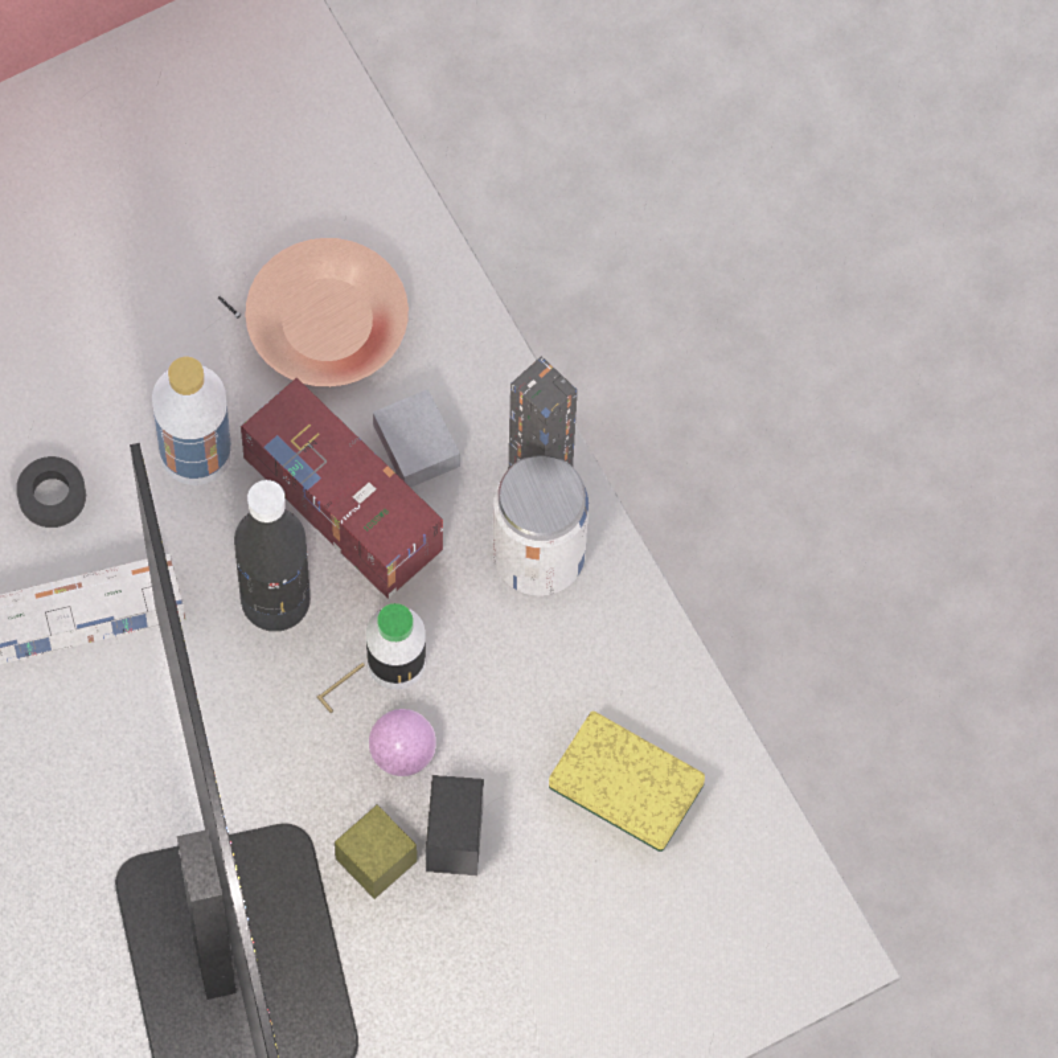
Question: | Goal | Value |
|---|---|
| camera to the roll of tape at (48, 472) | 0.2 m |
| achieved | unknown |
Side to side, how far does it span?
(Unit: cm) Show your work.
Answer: Distance ≈ 426.2 cm
Opposite edges: (17, 491), (85, 491)
Span in pixels = 85 − 17 = 68 px
Focal length ≈ 4950 px
Real span = distance × span in pixels / focal length = 426.2 × 68 / 4950 = 5.9 cm
